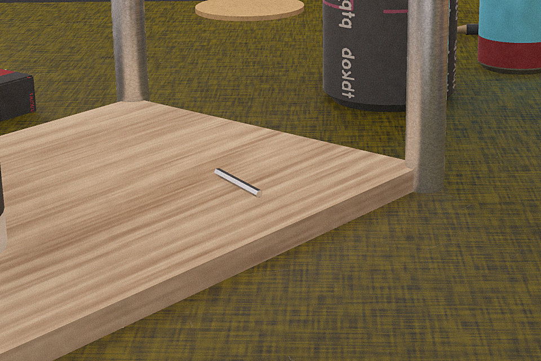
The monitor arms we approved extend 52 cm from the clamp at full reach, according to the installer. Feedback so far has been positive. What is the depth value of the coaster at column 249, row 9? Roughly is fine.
100 cm.
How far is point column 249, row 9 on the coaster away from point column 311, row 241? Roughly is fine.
51 cm.
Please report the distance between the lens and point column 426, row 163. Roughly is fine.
57 cm.
